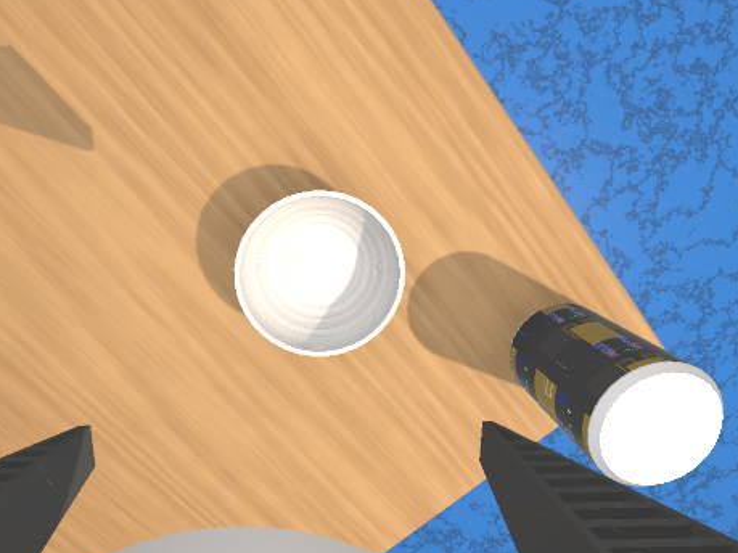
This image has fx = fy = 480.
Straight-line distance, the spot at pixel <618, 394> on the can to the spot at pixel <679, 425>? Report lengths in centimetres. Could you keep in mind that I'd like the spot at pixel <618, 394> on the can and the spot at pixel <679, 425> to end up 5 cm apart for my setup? about 4 cm
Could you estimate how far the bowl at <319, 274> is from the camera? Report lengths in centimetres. about 32.1 cm
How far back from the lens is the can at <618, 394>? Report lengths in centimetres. about 24.9 cm
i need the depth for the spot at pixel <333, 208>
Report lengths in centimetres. about 30.2 cm
